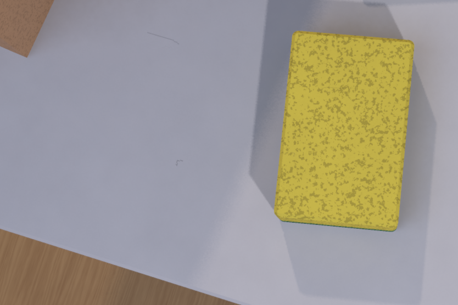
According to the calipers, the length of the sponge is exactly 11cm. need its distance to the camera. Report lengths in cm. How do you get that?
Real size = 11.0 cm (given)
Edges: (335, 226), (352, 35)
Apparent size = √((352 − 335)² + (226 − 35)²) = 192 px
Focal length ≈ 1060 px
Depth = focal length × real size / apparent size = 1060 × 11.0 / 192 = 60.7 cm
